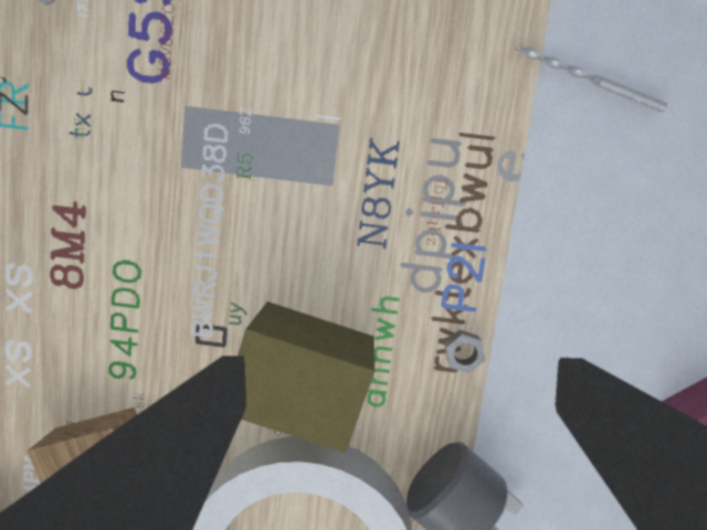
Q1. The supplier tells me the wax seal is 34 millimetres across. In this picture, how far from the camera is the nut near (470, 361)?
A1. 246 millimetres

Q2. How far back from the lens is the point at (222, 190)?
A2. 242 millimetres

